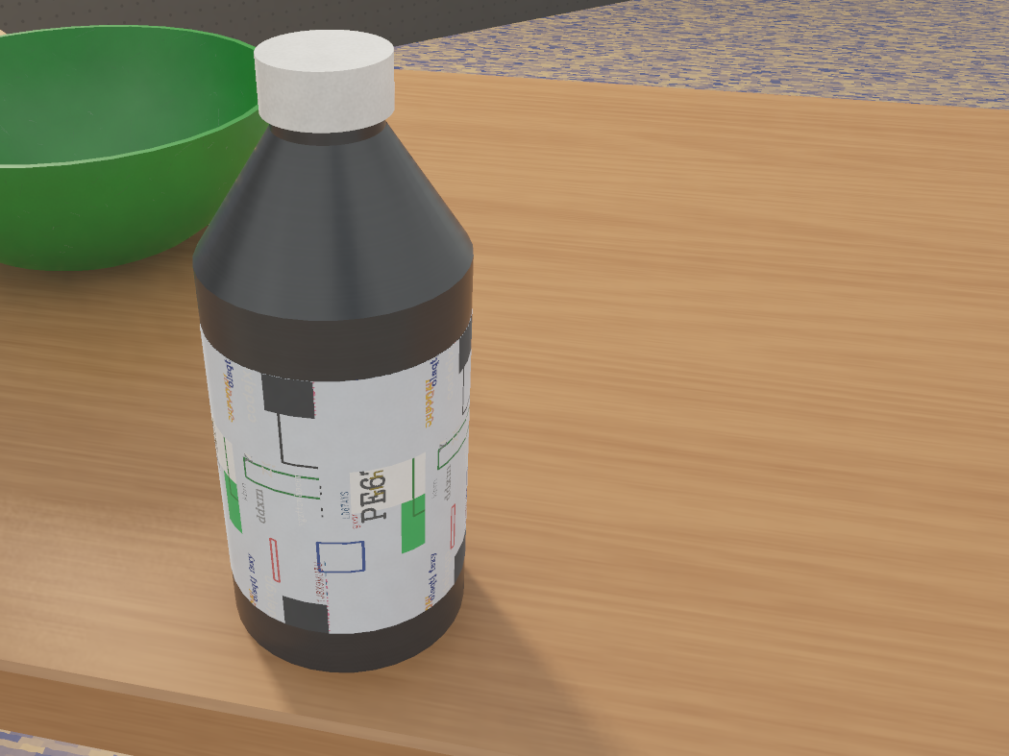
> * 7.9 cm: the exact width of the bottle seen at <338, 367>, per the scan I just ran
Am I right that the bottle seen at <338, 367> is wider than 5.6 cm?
Yep.
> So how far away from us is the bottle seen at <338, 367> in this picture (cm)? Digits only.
30.3
